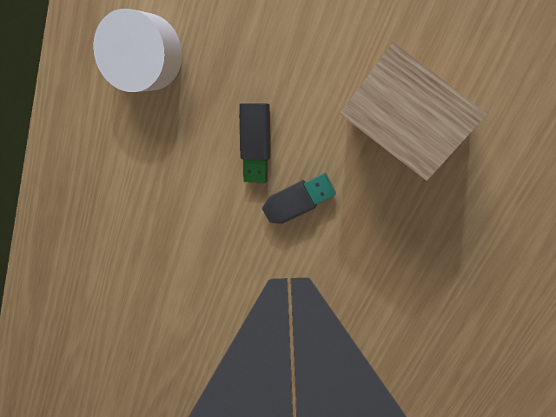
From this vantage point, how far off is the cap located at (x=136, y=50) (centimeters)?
21.6
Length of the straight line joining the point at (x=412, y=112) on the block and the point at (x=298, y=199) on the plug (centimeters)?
7.4
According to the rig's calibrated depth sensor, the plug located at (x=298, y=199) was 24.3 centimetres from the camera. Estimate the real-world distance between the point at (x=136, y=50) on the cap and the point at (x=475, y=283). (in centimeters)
21.5
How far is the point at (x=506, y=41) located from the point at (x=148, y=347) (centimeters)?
27.8
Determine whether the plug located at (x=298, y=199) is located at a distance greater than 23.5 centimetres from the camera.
Yep
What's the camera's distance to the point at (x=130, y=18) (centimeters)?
22.6
